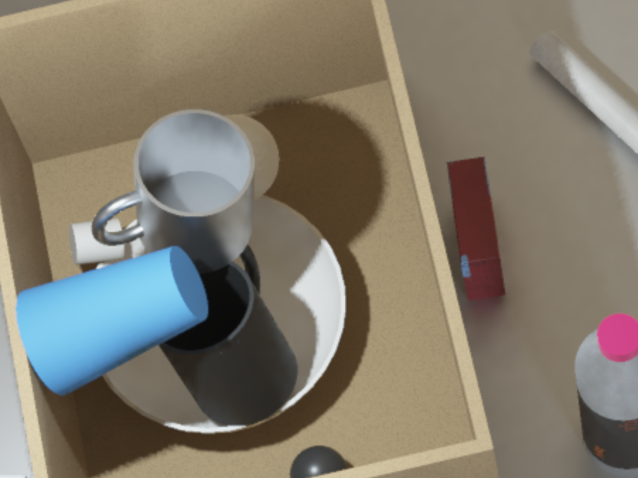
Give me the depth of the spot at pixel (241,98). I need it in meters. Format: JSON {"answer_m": 2.35}
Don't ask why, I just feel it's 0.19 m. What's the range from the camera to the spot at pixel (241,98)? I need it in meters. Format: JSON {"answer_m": 2.35}
